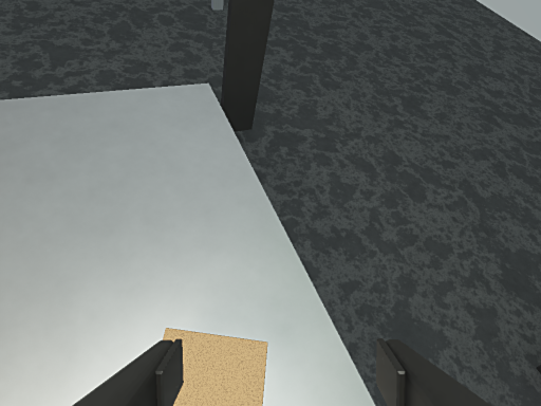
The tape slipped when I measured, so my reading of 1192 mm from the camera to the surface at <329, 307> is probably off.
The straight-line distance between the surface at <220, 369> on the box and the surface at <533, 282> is 1849 mm.
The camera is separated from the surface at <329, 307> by 1345 mm.
